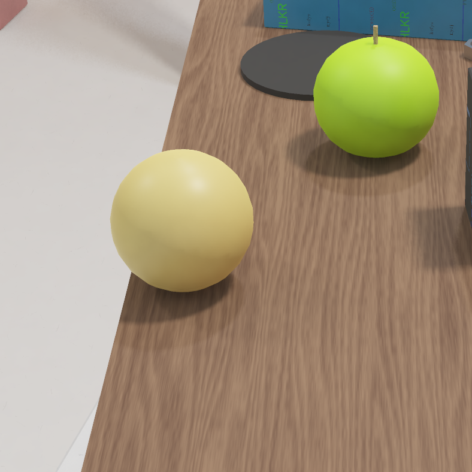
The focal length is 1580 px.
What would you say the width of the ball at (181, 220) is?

~2.6 in

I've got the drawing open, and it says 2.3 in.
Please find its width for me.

2.3 in

